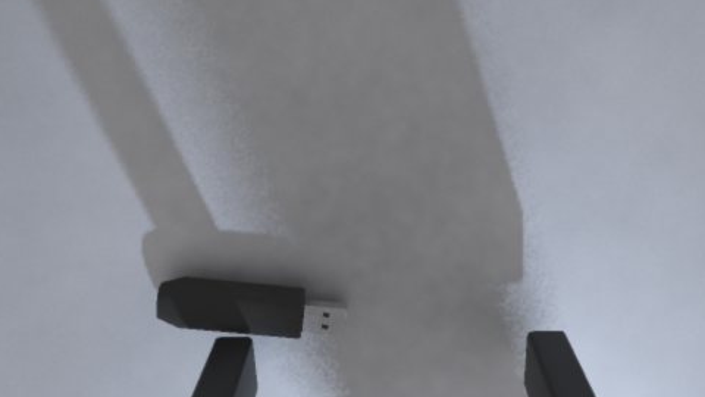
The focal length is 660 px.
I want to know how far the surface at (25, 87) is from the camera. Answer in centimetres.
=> The depth is 17.4 cm.
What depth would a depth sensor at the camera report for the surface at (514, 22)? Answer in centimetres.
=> 17.3 cm.
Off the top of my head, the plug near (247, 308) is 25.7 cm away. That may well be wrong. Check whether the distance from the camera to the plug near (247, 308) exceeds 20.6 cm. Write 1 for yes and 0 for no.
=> 0
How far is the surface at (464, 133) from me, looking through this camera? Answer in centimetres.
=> Close to 18 cm.
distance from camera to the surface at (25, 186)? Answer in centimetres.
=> Depth: 18 cm.
